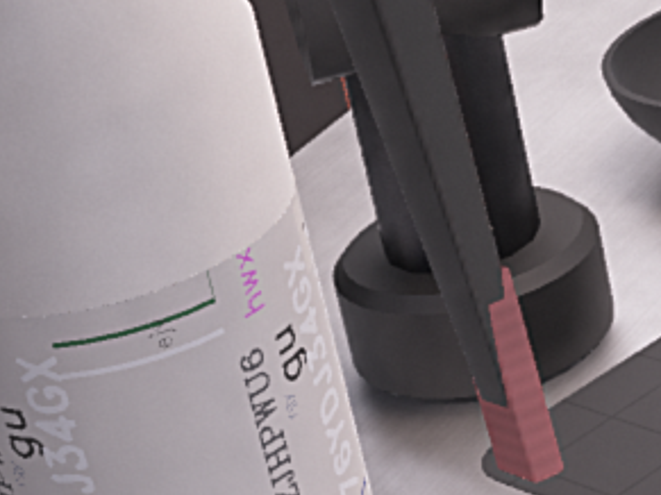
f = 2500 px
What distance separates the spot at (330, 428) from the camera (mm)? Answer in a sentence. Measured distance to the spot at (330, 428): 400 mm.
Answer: The camera is 400 mm from the spot at (330, 428).
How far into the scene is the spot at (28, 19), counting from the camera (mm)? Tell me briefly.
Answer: 358 mm.
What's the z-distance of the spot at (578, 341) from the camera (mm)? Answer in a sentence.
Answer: That's 577 mm.
